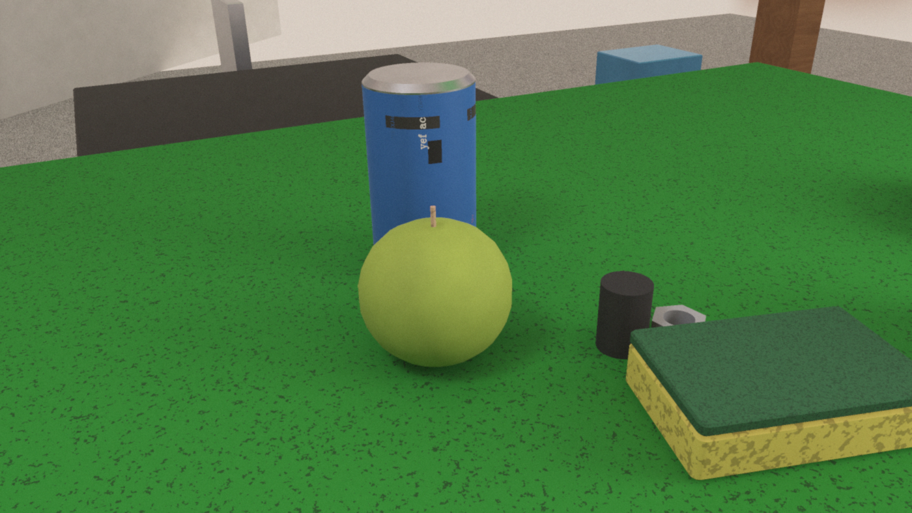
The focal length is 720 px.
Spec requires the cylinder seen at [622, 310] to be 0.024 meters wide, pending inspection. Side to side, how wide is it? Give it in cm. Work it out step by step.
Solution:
Depth ≈ 36.2 cm
Opposite edges: (598, 313), (649, 317)
Size in pixels = √((649 - 598)² + (317 - 313)²) = 51 px
True size = depth · size in pixels / focal length = 36.2 · 51 / 720 = 2.6 cm
